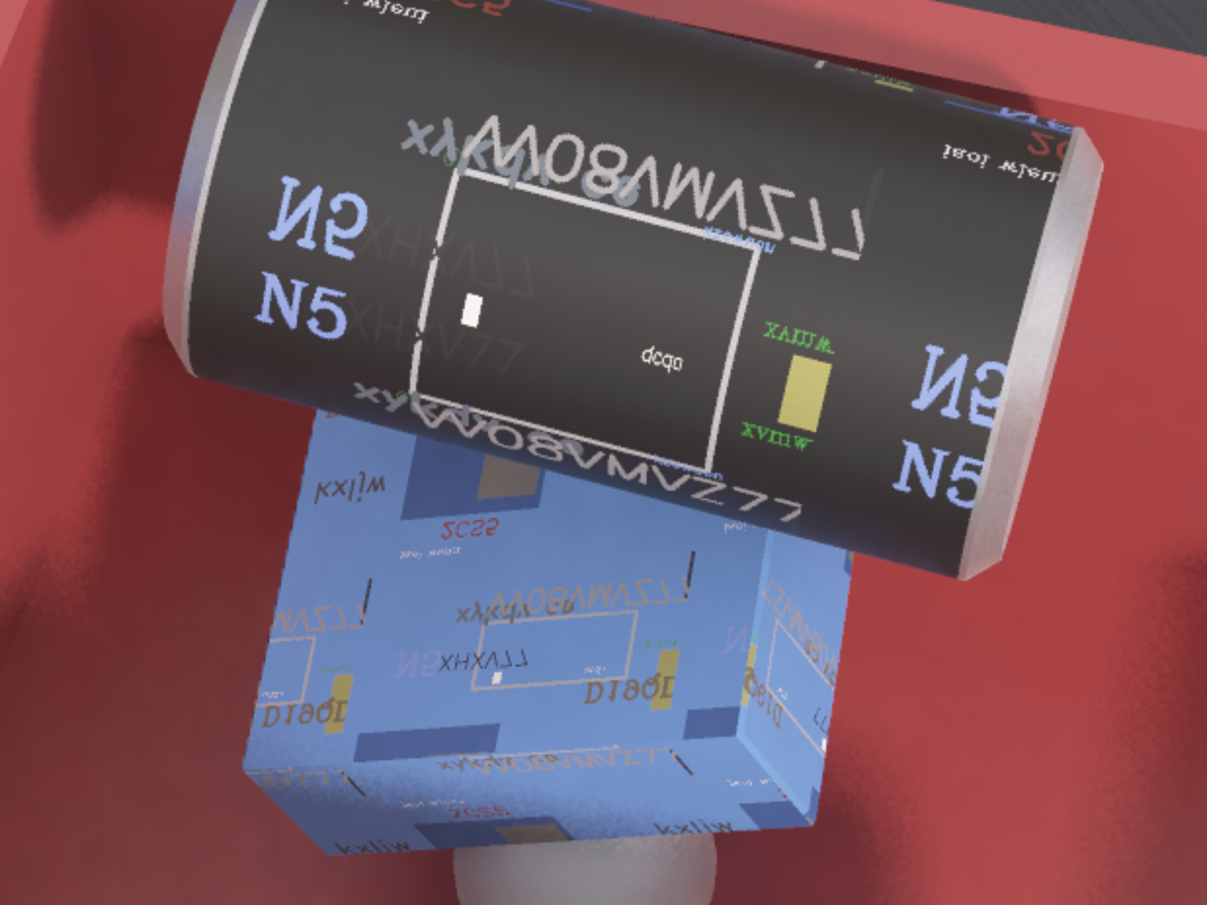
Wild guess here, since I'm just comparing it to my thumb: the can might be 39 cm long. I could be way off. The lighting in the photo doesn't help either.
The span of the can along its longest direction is 12.2 cm.
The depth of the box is 78.3 cm.
